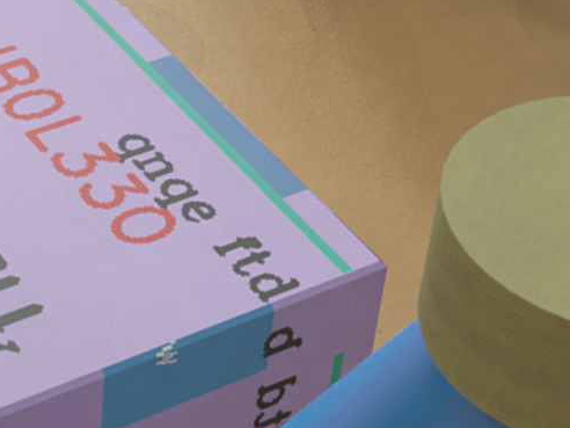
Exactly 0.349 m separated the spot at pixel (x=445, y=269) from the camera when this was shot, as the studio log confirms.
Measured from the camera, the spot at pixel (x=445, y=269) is 0.349 m away.
